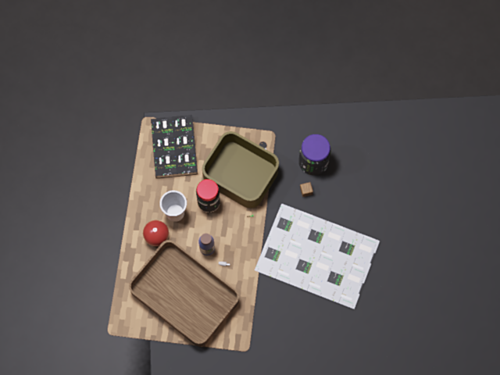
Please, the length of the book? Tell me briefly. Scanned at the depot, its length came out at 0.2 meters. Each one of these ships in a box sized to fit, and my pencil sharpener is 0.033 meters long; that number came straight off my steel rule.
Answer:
0.2 meters.
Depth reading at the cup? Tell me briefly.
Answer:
It's 3.4 meters away.
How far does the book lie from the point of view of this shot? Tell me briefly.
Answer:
Depth: 3.4 meters.
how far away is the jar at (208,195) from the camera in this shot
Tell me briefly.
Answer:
That's 3.3 meters.
